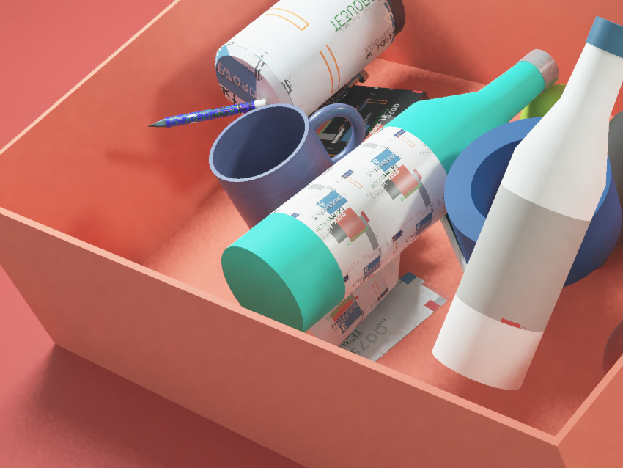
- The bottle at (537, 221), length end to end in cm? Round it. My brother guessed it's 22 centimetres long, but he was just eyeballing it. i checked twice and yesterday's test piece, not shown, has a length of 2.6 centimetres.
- 23 centimetres
